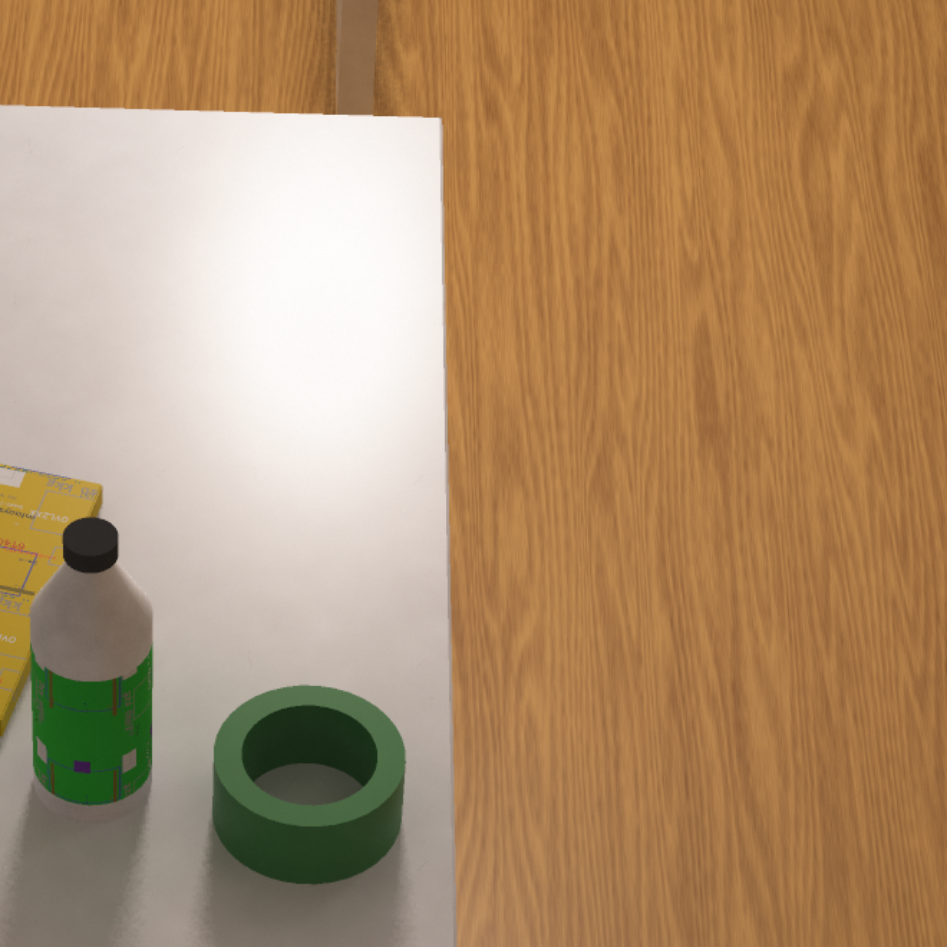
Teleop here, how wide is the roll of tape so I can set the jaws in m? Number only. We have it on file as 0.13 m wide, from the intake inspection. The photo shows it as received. 0.13
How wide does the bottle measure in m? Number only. 0.08
